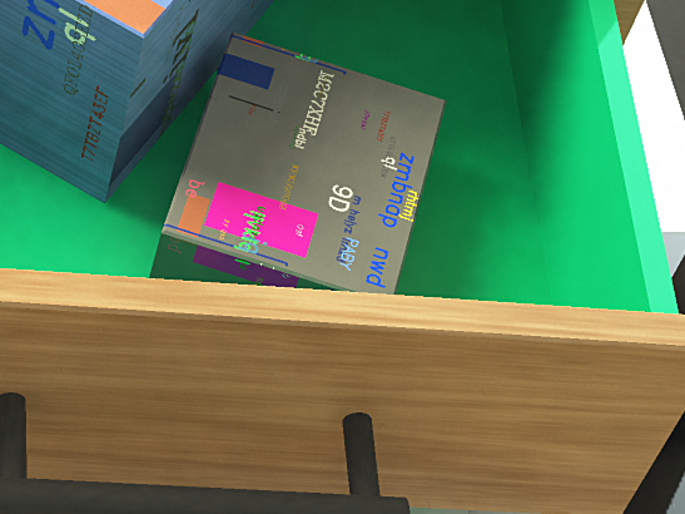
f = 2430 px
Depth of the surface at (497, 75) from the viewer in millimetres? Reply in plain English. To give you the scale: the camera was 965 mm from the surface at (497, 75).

No need to estimate: it's 965 mm.

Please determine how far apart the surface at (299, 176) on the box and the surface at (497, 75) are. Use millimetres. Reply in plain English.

It comes to 132 mm.

